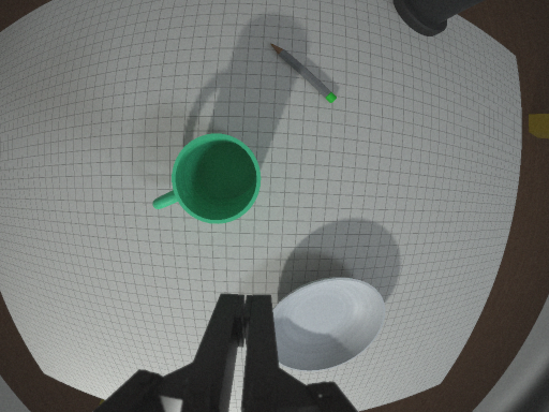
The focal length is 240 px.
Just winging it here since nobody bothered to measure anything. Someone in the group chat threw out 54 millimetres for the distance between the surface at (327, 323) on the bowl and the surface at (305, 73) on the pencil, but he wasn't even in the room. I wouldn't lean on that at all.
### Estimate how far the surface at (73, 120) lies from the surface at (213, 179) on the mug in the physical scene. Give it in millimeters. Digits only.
215

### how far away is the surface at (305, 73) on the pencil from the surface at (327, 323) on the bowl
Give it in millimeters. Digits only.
323

